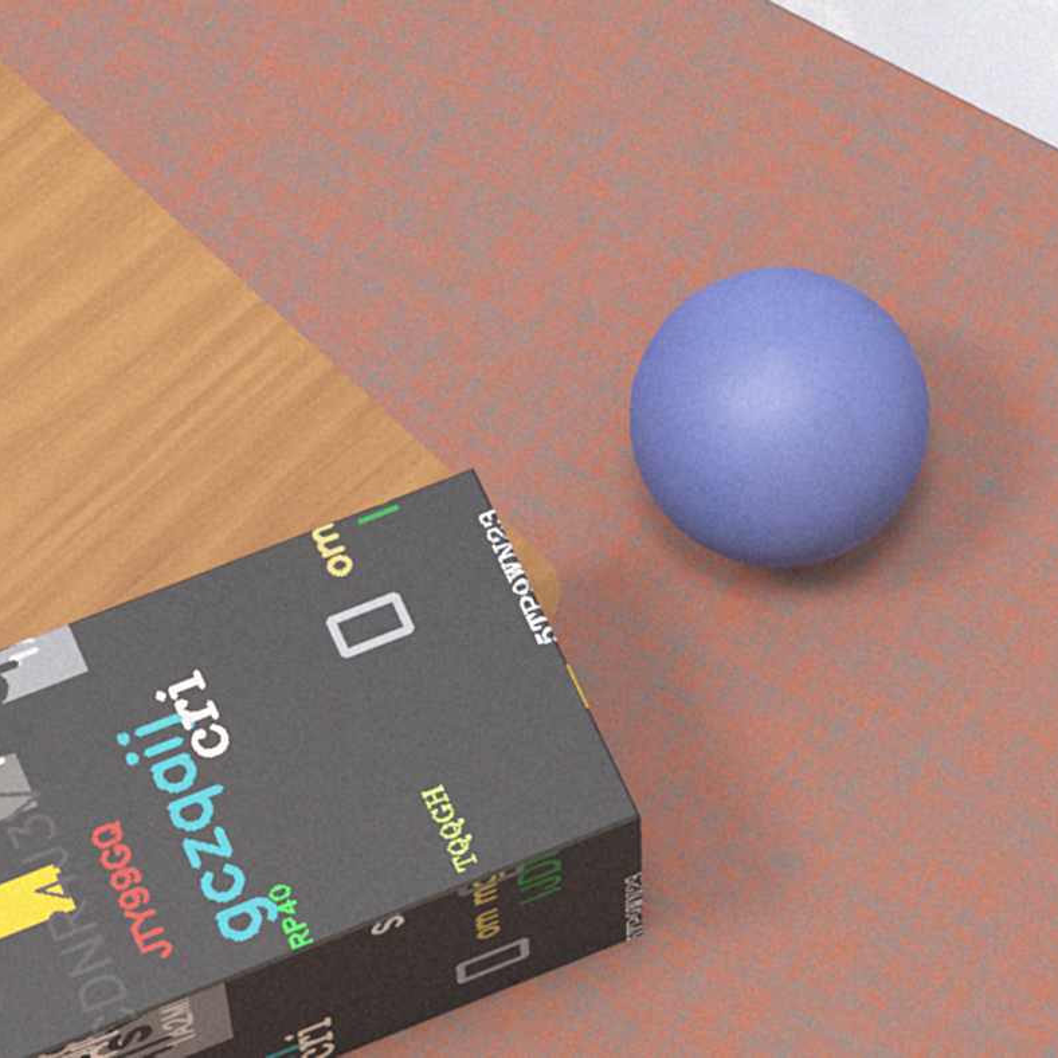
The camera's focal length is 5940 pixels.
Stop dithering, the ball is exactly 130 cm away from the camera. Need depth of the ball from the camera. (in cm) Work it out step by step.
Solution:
Distance ≈ 130.0 cm (your figure)
There's nothing to calculate: the depth is 130.0 cm.
